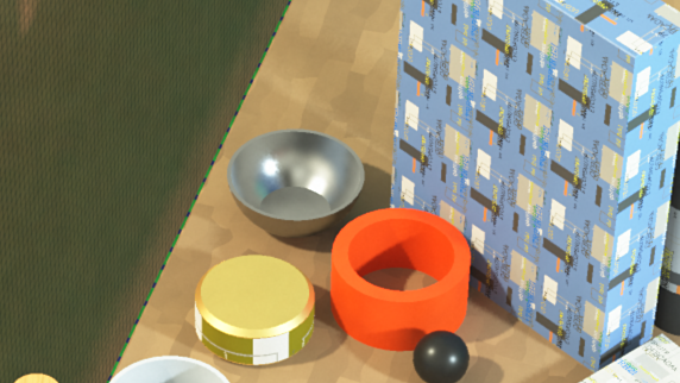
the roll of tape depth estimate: 2.42 m
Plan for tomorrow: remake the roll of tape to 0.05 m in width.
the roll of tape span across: 0.1 m
